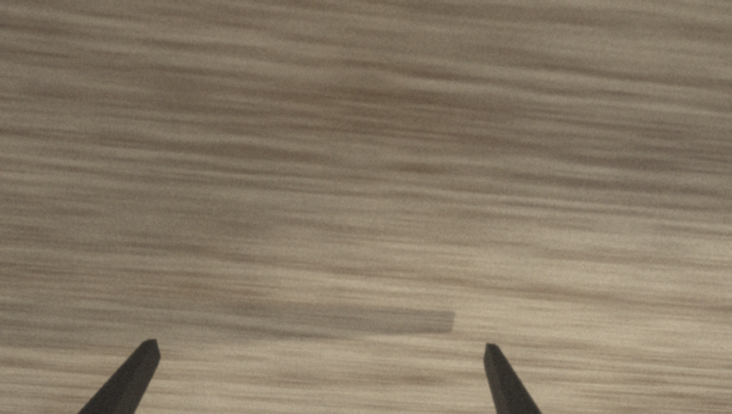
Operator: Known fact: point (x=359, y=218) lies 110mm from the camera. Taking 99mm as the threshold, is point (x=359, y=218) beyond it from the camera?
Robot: Yes
